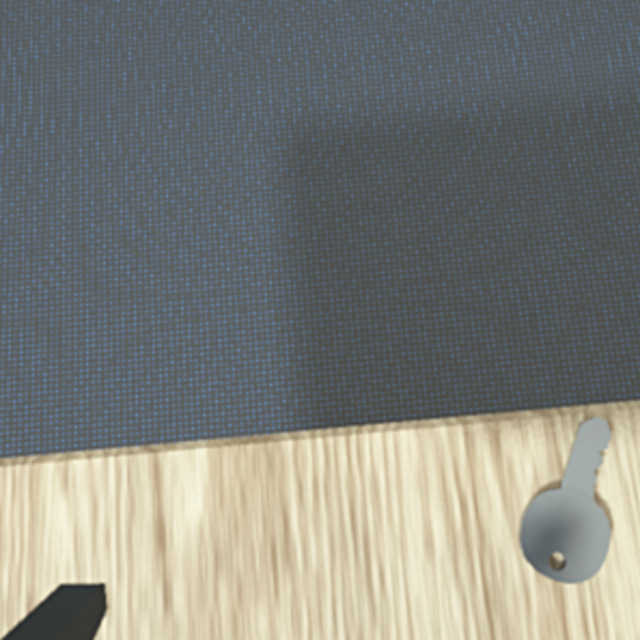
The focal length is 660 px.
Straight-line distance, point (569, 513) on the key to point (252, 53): 118 cm.
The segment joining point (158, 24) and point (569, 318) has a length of 90 cm.
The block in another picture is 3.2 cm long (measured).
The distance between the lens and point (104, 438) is 110 cm.
